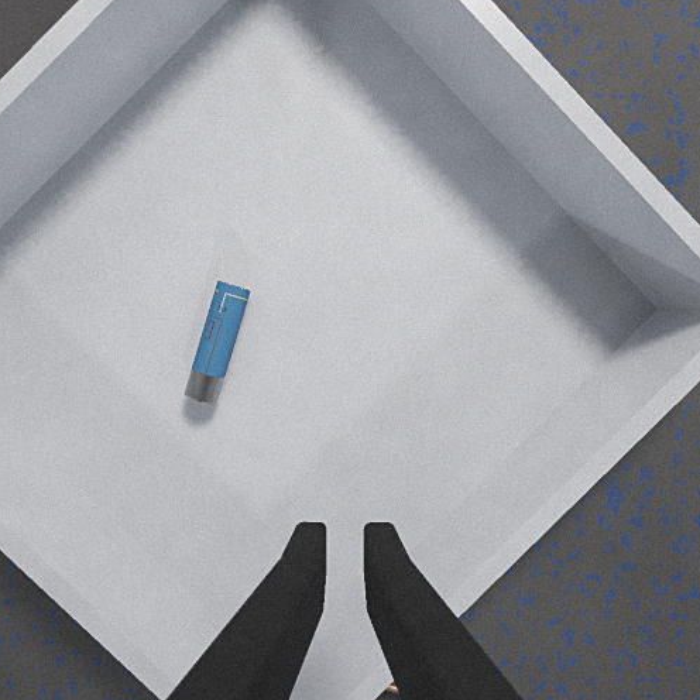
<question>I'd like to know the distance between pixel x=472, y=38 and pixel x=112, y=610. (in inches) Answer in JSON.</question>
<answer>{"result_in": 9.6}</answer>
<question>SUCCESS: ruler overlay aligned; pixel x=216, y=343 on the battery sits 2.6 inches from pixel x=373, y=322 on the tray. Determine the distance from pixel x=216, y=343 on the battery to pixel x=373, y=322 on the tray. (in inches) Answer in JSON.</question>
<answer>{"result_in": 2.6}</answer>
